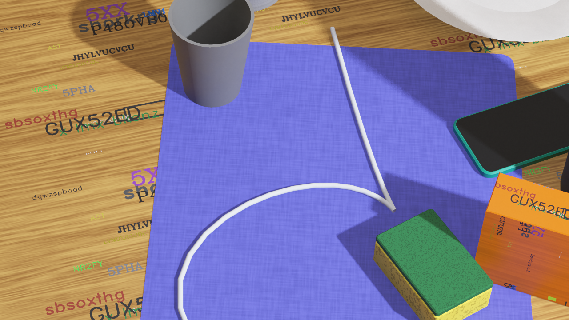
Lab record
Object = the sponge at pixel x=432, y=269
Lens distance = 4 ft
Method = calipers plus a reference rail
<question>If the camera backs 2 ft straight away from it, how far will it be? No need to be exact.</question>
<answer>6 ft</answer>
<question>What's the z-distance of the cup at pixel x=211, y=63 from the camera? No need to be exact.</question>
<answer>4 ft</answer>
